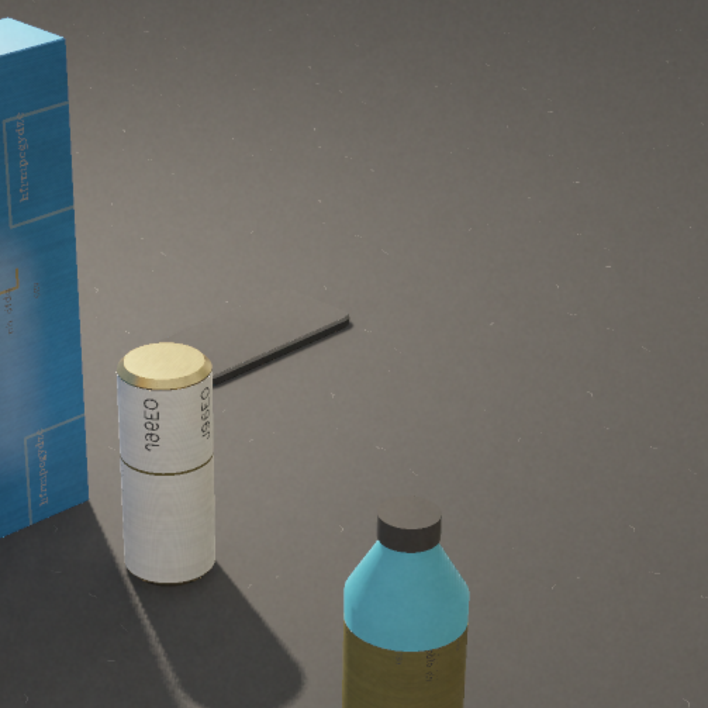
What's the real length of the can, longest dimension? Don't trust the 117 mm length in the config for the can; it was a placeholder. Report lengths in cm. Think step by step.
Distance from the camera: about 113.0 cm
Edge pixels: (163, 343), (168, 585)
Apparent span = sqrt((168 - 163)^2 + (585 - 343)^2) = 242 px
Focal length: about 2000 px
Actual span = distance from the camera * apparent span / focal length = 113.0 * 242 / 2000 = 13.7 cm
